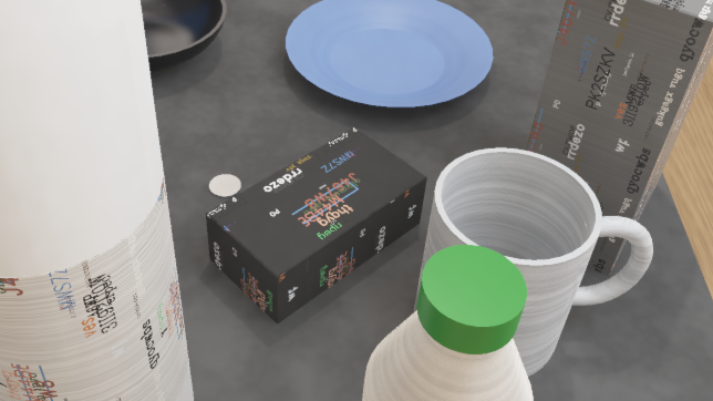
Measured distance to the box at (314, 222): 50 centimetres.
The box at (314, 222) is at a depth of 50 centimetres.
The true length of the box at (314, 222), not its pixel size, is 14 centimetres.
